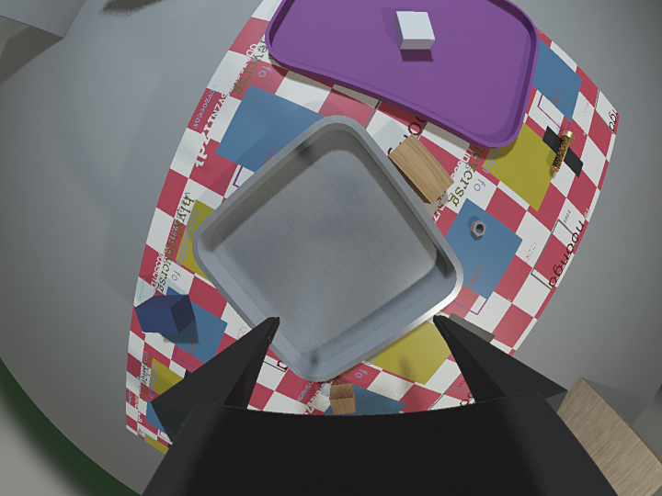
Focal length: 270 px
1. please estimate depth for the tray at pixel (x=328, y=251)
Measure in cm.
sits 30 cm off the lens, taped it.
30 cm
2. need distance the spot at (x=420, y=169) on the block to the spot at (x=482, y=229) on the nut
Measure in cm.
11 cm
